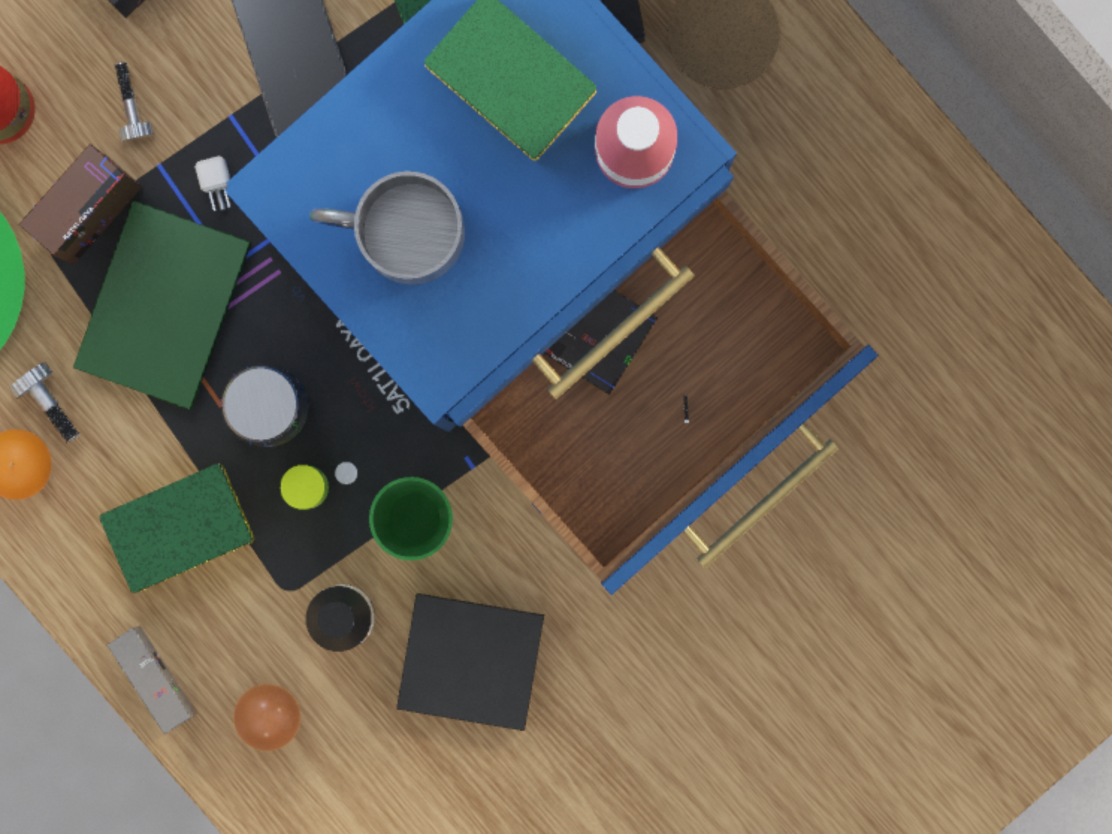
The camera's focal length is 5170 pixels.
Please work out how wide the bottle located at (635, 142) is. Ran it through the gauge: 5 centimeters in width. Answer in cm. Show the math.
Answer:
Actual span = 5.0 cm (as stated)
There's nothing to calculate: the width is 5.0 cm.
